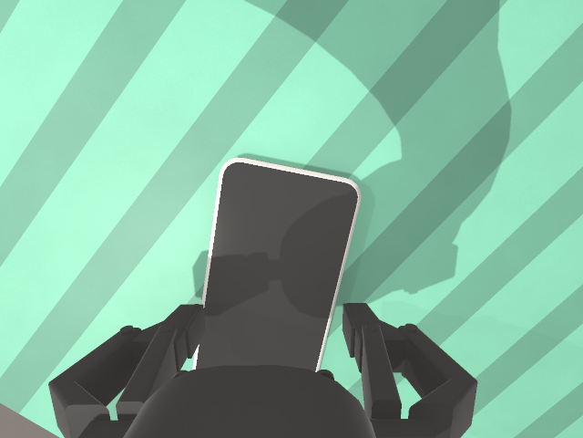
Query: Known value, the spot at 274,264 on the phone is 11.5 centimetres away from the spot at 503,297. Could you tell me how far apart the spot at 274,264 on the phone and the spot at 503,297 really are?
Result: 11.5 centimetres
